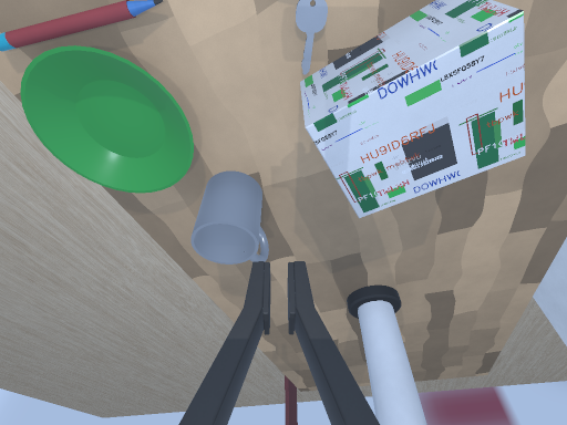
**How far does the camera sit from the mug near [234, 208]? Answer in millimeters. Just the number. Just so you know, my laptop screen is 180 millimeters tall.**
276

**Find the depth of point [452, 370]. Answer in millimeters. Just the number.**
781

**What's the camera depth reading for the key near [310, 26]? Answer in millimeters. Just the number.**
218

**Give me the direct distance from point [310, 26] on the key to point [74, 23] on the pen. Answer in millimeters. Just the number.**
173

